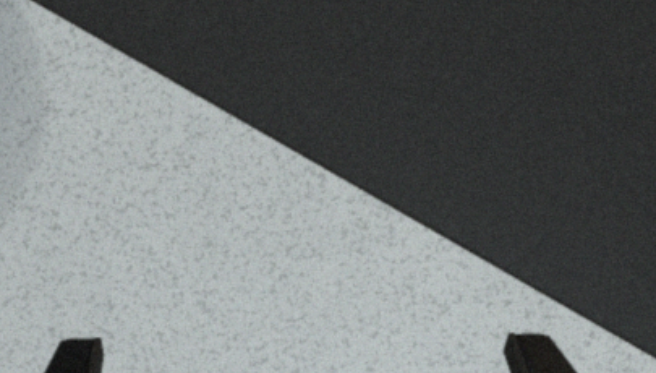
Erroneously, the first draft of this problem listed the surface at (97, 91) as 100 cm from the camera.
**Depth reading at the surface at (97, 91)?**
23.8 cm

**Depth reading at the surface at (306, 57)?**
24.6 cm

